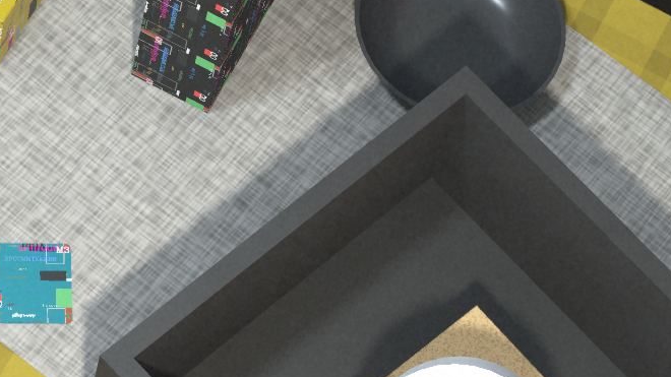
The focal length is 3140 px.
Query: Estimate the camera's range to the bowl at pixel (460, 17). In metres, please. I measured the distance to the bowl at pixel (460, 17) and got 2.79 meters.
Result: According to the information above, 2.79 meters.
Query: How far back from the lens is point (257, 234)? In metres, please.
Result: Depth: 2.49 meters.
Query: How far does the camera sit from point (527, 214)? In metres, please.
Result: The camera is 2.62 meters from point (527, 214).
